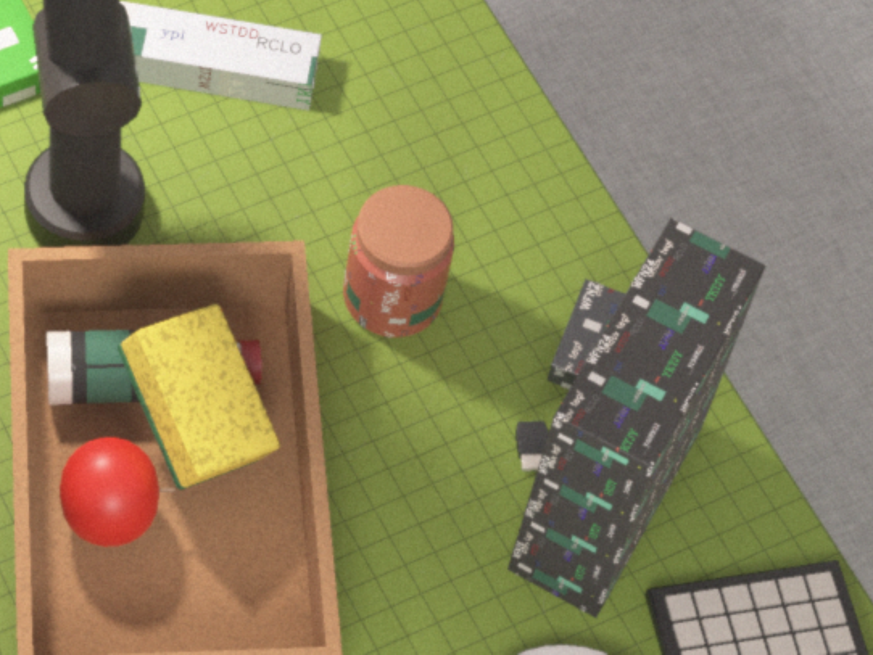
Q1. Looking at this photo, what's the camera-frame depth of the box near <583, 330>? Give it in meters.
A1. 2.02 metres

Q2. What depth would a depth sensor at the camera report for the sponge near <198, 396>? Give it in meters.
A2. 1.92 metres

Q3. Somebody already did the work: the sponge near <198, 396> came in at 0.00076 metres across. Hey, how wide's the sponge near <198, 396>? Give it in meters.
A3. 0.00076 metres can't be right. It looks like about 0.07 metres.

